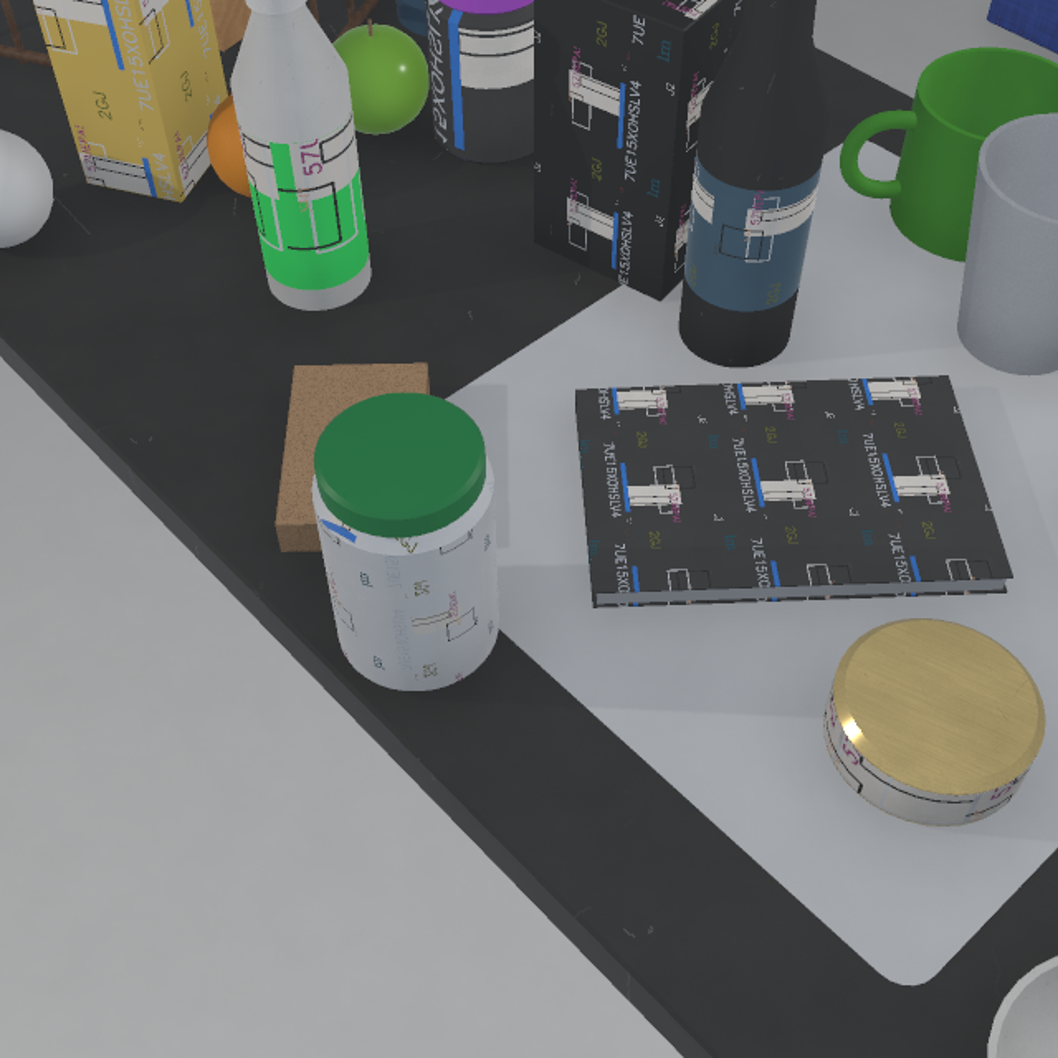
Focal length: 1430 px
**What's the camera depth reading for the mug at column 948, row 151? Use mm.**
The depth is 763 millimetres.

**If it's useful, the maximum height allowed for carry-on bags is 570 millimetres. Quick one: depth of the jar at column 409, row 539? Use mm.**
554 millimetres, roughly.

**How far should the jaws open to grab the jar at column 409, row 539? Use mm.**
Probably around 70 millimetres.

